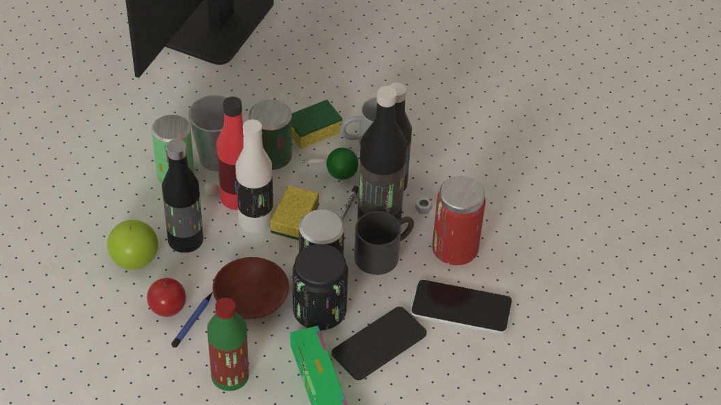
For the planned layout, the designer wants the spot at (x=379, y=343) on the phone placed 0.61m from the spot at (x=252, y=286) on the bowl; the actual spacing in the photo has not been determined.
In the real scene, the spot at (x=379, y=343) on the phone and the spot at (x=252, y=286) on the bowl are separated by 0.24m, point to point.
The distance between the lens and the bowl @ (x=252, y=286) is 2.37m.
